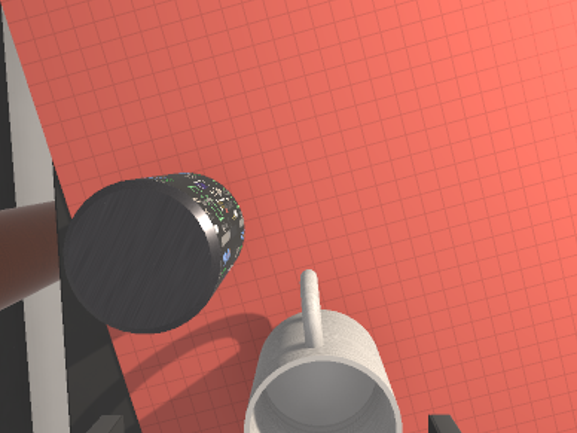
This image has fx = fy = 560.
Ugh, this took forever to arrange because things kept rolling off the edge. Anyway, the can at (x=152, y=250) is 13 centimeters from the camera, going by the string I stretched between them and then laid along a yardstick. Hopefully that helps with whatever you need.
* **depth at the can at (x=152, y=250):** 13 centimeters
